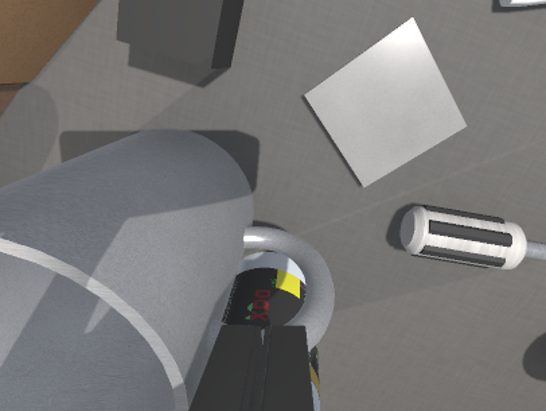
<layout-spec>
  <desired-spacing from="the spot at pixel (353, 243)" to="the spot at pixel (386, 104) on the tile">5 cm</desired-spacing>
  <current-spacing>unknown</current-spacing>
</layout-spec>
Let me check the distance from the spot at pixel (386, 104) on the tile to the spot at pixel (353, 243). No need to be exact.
Around 7 cm.
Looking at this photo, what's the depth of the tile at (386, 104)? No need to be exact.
Around 14 cm.
